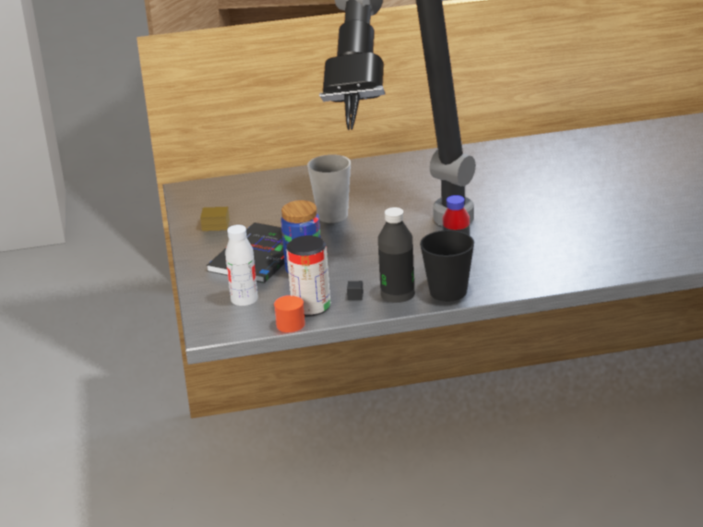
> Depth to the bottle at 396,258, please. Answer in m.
2.2 meters
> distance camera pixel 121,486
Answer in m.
2.87 meters
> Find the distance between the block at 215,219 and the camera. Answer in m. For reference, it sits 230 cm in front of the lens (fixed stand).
2.3 meters
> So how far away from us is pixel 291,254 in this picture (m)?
2 meters
